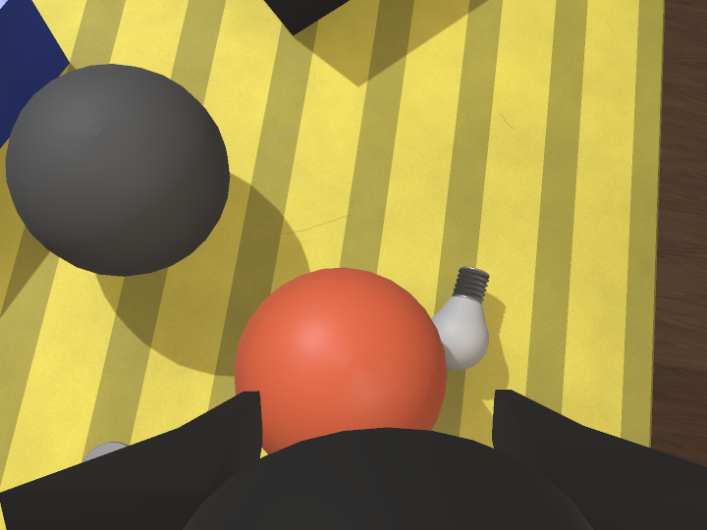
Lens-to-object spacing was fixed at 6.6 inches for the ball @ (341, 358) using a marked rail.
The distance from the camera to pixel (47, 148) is 6.8 inches.
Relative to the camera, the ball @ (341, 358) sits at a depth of 6.6 inches.
